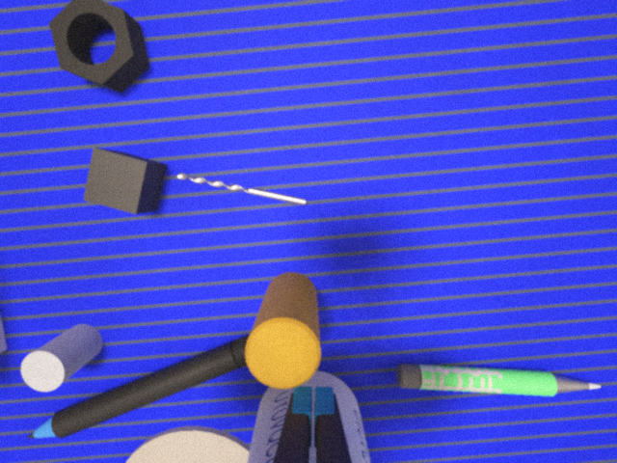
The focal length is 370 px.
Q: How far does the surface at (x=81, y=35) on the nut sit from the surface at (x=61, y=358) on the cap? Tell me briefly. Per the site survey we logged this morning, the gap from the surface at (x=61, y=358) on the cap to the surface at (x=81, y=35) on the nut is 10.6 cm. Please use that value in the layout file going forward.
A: I get 10.6 cm.
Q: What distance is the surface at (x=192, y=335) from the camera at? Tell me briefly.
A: The depth is 14.2 cm.
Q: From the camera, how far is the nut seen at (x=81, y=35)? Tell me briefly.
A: It's 12.1 cm away.
